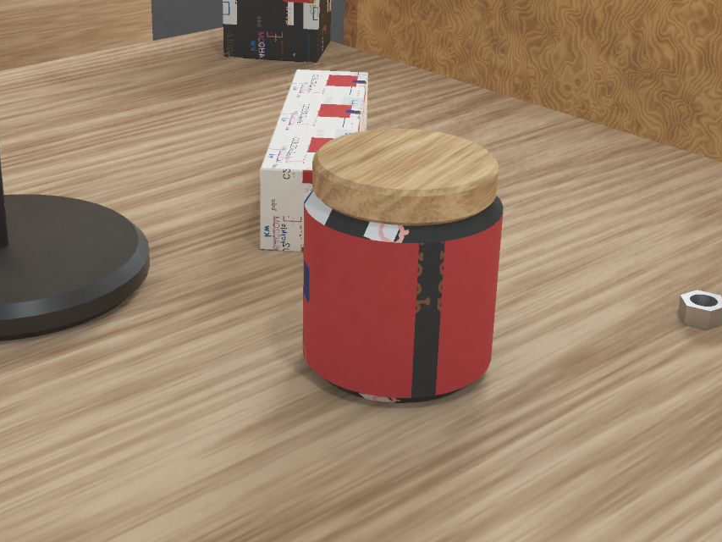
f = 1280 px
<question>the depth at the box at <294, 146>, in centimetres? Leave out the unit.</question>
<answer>67.4</answer>
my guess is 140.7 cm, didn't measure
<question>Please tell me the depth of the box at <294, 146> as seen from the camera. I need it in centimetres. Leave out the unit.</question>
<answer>67.4</answer>
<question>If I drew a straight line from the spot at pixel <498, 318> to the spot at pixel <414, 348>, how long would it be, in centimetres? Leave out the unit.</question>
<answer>10</answer>
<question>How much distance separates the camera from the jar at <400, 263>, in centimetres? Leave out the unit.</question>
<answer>49.5</answer>
